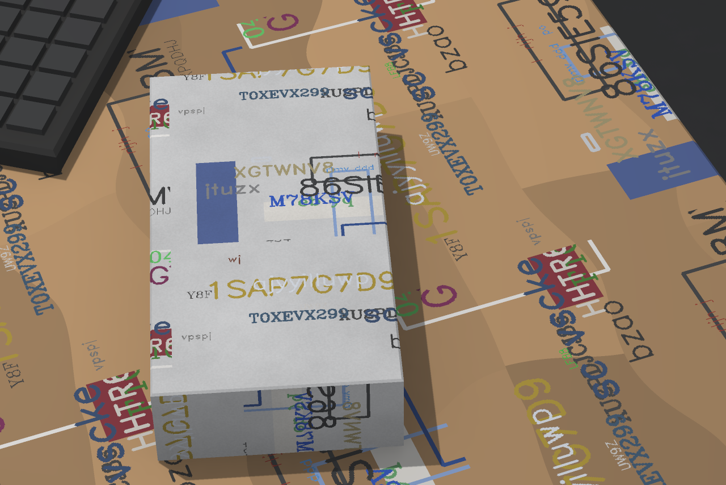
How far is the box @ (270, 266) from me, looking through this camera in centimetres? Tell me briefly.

86.1 centimeters, roughly.

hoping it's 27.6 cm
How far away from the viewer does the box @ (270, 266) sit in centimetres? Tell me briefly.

86.1 centimeters.

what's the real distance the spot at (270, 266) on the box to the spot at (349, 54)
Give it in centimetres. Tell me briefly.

Roughly 17.6 centimeters in a straight line.

